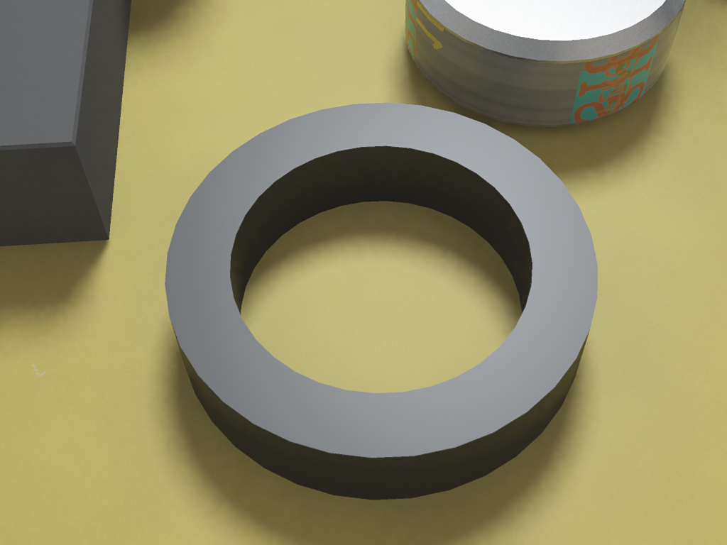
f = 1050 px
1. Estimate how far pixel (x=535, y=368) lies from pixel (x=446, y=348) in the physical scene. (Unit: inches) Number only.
1.4
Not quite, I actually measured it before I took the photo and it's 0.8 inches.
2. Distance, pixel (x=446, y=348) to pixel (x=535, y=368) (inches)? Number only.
0.8
